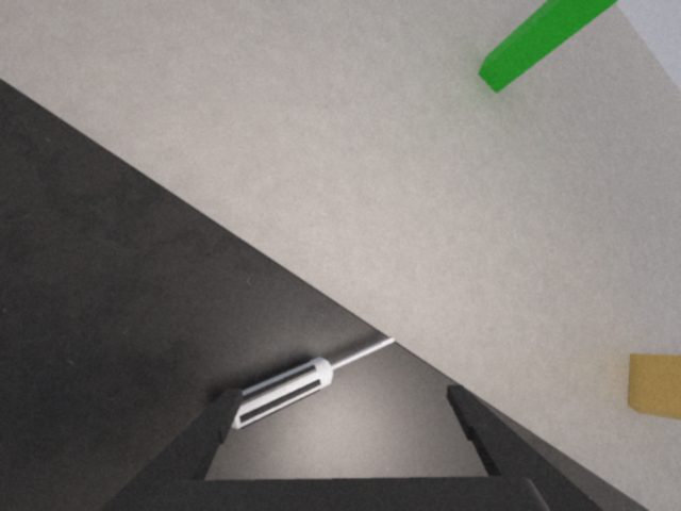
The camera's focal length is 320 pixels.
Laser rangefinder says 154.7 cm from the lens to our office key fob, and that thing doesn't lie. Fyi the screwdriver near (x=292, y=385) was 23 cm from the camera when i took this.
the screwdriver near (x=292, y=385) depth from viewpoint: 23 cm.
